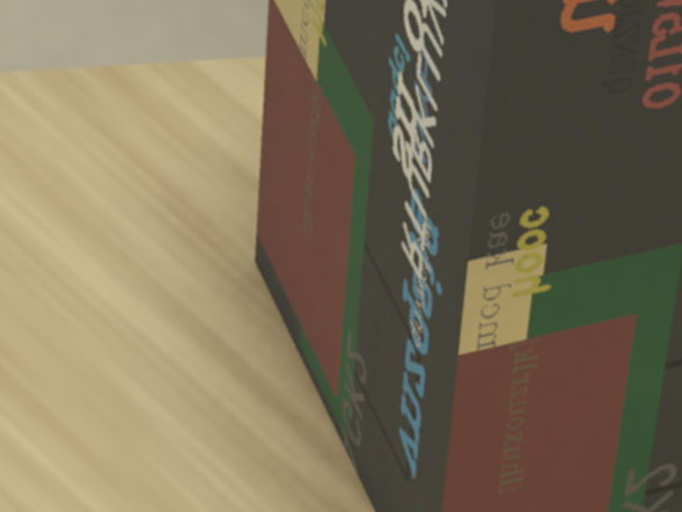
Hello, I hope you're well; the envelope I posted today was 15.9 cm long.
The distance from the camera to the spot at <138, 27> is 78.6 cm.
